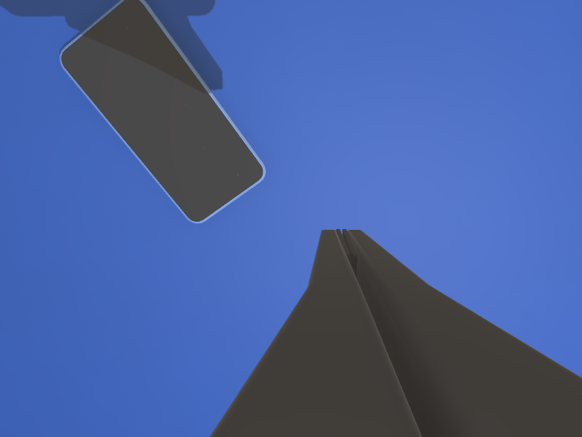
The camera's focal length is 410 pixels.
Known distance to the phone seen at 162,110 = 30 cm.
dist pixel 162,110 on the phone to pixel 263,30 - 9.3 cm
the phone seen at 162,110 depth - 30 cm
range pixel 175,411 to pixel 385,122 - 32.4 cm
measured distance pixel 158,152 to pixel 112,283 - 12.3 cm
